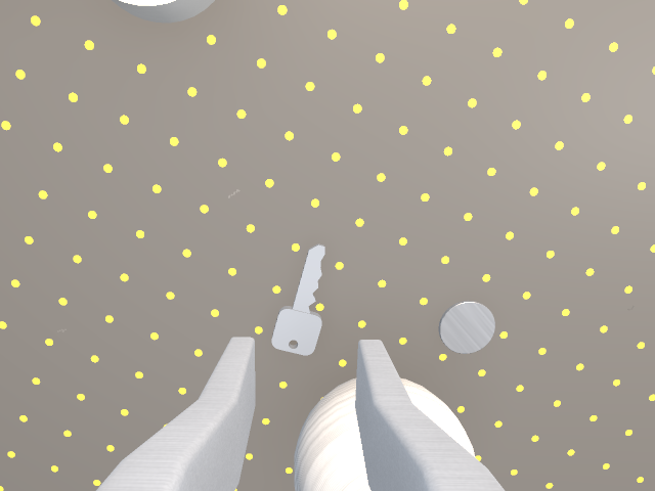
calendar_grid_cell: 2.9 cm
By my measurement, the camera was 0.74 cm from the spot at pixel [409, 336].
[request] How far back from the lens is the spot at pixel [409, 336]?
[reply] About 18.6 cm, going by the photo. Is 0.74 cm a typo?
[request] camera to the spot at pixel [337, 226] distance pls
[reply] 17.3 cm.
